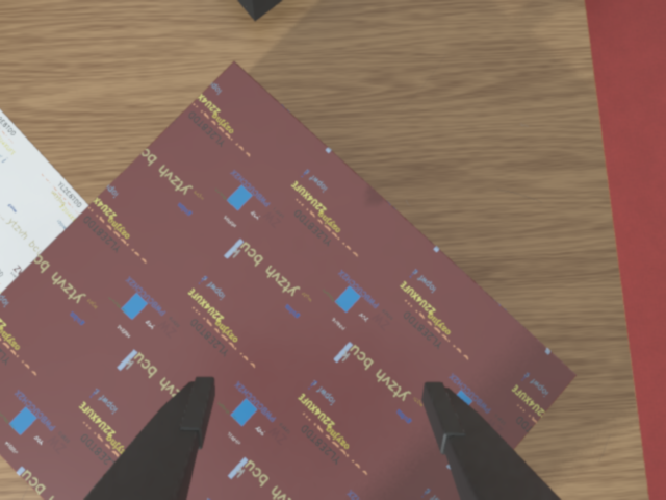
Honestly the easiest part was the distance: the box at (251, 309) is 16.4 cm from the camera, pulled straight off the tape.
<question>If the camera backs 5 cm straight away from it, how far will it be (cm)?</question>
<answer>21.4 cm</answer>
